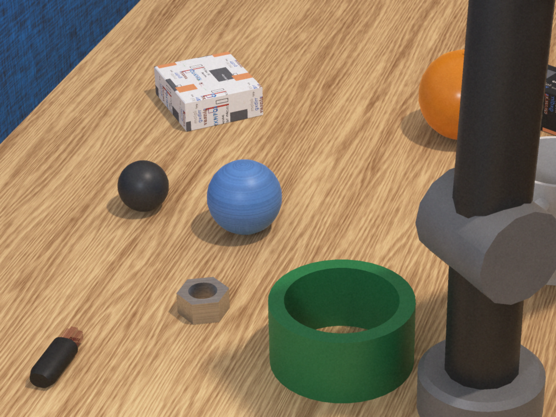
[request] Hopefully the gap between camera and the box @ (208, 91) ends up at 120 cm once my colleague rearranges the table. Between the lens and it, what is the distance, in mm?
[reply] 1351 mm.
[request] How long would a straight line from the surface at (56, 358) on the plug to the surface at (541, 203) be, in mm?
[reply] 347 mm.
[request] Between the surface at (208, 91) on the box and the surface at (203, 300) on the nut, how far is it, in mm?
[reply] 298 mm.
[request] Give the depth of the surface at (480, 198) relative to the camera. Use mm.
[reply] 914 mm.
